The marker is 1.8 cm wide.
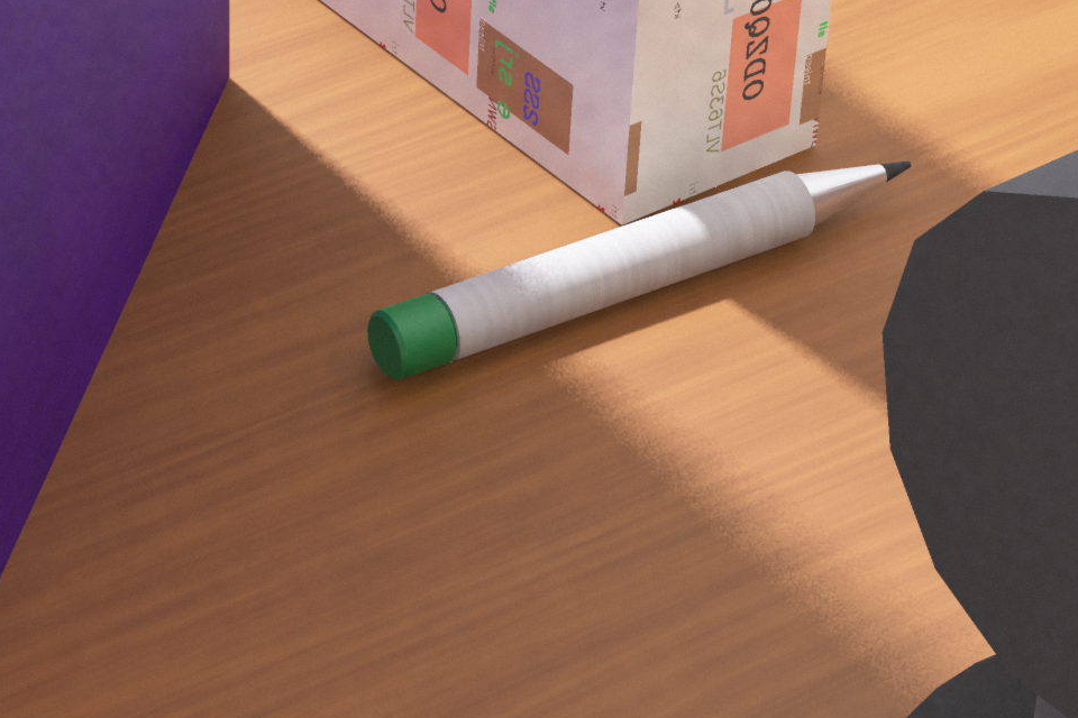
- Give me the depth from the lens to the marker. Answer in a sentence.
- The camera is 104.6 cm from the marker.
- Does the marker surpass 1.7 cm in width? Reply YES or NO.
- YES
